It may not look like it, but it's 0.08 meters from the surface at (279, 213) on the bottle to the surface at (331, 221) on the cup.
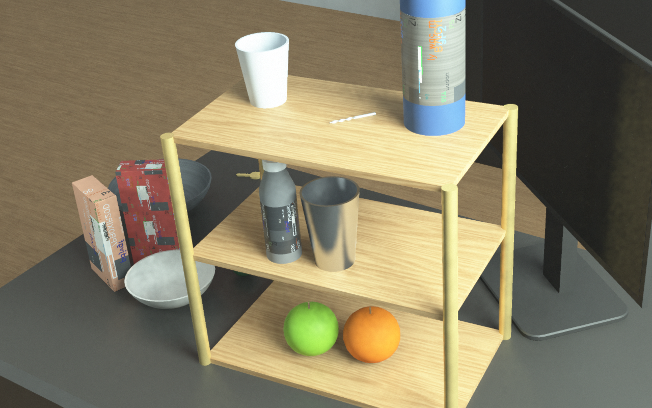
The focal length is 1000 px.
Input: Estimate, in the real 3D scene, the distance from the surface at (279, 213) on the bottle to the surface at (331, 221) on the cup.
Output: 0.08 meters
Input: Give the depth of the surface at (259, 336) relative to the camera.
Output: 1.57 meters
